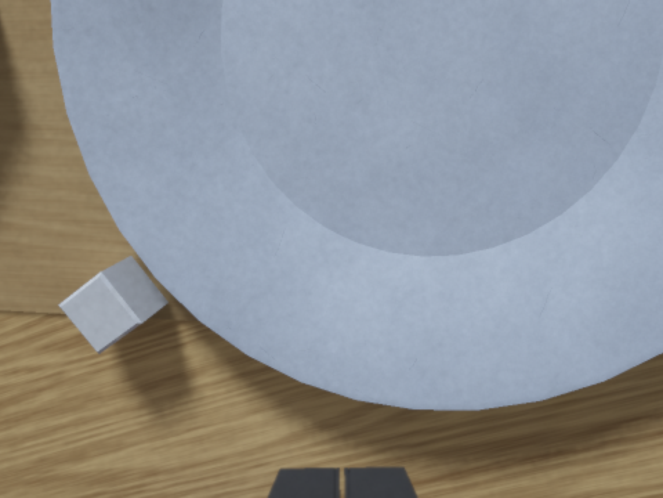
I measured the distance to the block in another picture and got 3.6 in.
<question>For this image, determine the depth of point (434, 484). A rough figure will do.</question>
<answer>10 in</answer>
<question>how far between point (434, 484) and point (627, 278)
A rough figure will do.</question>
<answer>5 in</answer>
